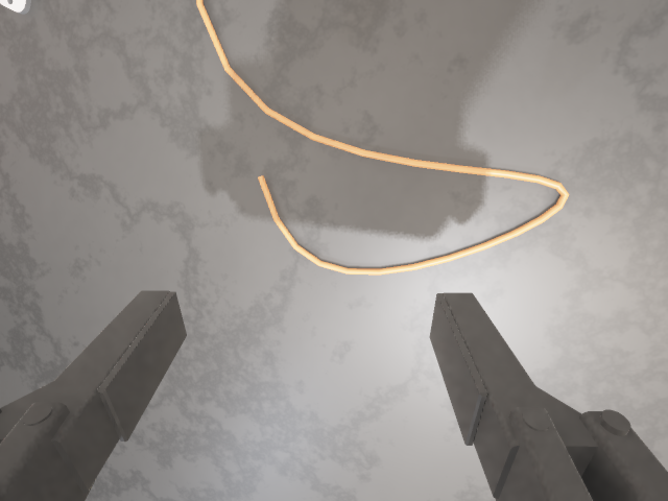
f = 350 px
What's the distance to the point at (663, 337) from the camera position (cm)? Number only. 16.6
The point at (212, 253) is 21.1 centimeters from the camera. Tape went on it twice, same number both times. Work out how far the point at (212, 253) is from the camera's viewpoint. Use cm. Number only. 21.1
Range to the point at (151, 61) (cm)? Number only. 19.3
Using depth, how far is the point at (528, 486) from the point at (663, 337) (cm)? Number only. 16.1
